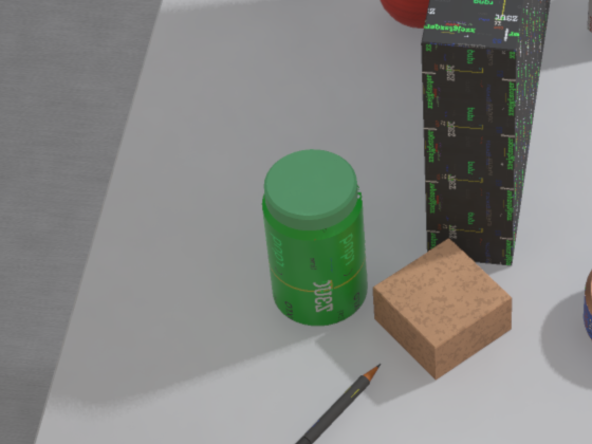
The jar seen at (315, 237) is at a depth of 1.38 meters.
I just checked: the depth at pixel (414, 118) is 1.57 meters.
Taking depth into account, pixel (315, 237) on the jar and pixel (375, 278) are 0.11 meters apart.
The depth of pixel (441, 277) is 1.42 meters.
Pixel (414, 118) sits 1.57 meters from the camera.
